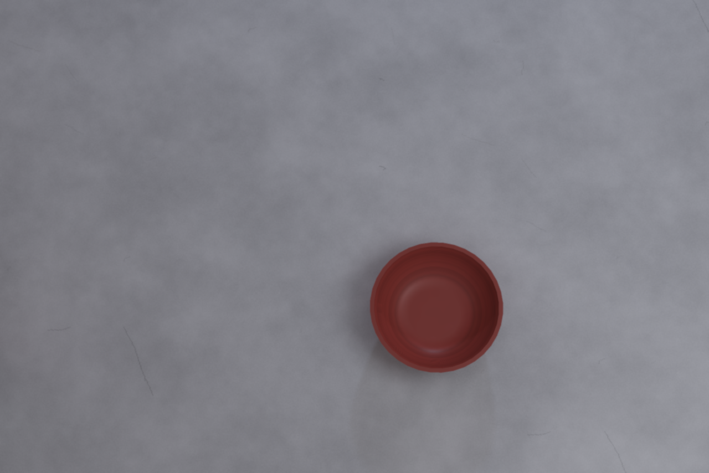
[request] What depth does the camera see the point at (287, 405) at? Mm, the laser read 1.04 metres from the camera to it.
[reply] 1.04 metres
